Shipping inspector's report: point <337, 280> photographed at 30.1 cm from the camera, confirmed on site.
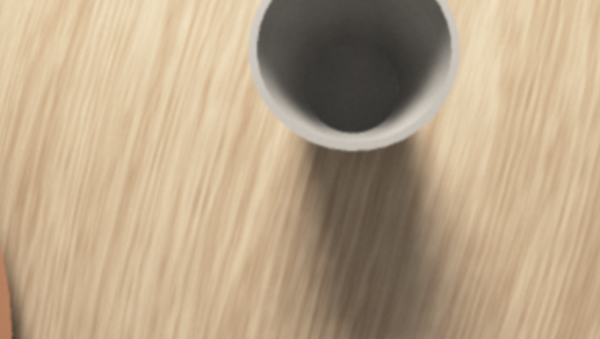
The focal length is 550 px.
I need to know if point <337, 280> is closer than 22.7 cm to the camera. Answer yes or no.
no
